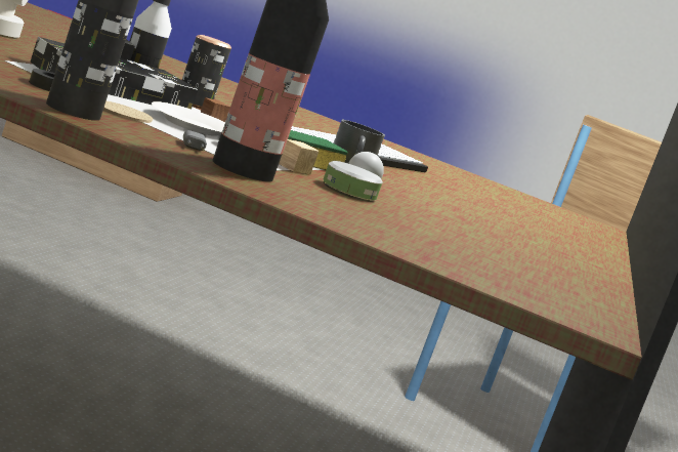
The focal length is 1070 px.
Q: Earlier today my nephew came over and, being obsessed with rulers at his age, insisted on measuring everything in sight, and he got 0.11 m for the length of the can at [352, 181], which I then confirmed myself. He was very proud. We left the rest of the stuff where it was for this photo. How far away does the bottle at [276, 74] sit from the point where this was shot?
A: Approx. 1.91 m
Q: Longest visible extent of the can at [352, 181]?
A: 0.11 m
